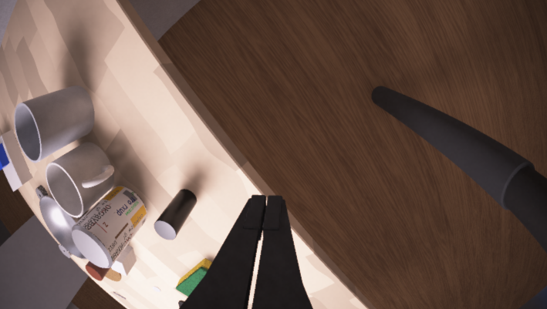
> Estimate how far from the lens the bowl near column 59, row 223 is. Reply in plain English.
The bowl near column 59, row 223 sits about 37.3 cm away.
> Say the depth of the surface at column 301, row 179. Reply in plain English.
Depth: 115.9 cm.
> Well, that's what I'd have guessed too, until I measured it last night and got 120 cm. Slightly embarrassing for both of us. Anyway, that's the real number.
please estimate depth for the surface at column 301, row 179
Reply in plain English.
That's 120 cm.
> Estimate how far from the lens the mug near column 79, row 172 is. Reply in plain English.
The depth is 25.7 cm.
